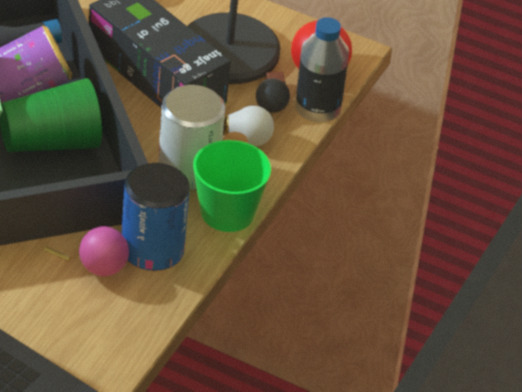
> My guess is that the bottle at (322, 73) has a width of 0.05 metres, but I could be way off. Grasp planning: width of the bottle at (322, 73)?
0.06 metres
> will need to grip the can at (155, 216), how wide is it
0.07 metres
